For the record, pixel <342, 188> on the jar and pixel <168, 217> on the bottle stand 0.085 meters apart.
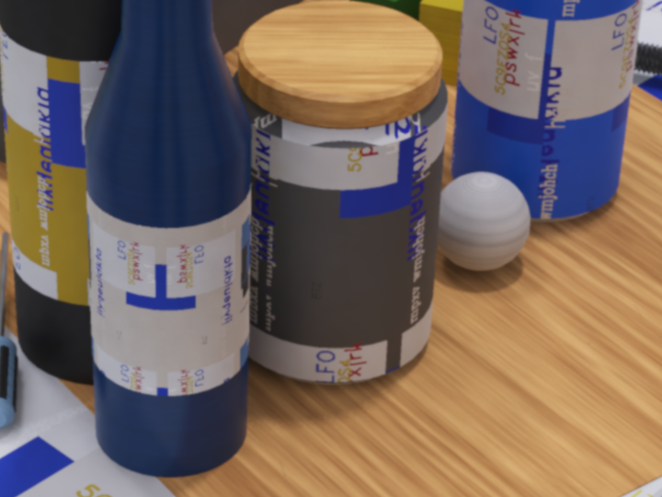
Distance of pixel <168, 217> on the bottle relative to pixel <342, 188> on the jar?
0.085 meters
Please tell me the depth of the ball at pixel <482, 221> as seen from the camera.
approx. 0.903 meters
